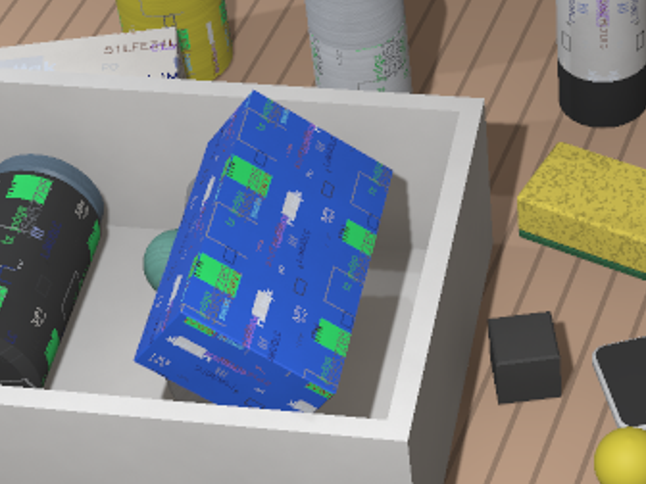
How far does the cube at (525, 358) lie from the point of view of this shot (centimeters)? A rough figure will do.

About 119 cm

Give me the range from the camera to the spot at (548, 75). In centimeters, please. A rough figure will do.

About 142 cm

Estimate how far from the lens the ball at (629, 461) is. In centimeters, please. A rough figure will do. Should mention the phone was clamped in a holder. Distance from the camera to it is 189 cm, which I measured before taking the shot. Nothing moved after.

189 cm

